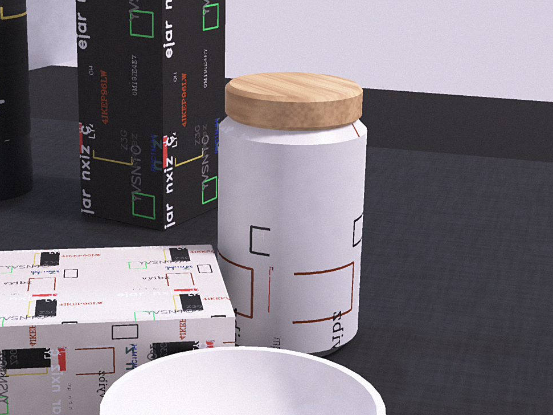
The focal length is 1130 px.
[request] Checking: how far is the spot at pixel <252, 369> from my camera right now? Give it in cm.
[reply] 44 centimeters
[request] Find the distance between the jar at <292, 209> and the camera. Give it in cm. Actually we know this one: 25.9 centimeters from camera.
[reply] 25.9 centimeters
